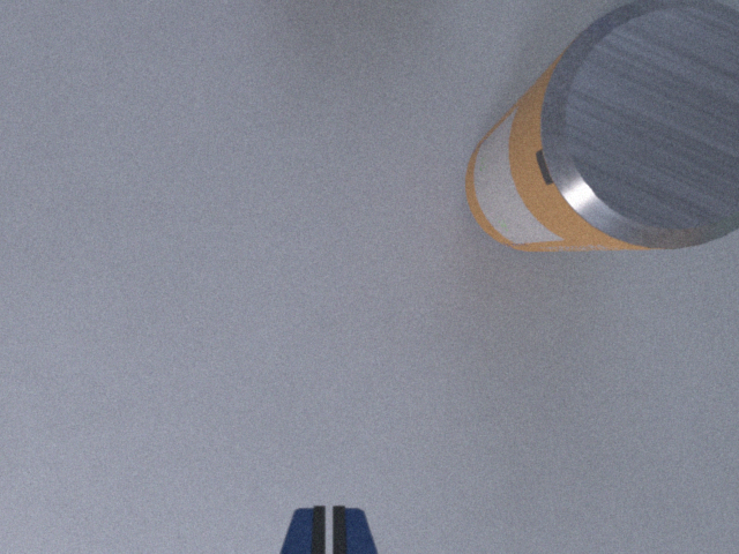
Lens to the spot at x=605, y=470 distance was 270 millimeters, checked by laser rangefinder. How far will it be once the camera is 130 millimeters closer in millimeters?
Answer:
140 millimeters
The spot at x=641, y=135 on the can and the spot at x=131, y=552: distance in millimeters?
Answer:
238 millimeters
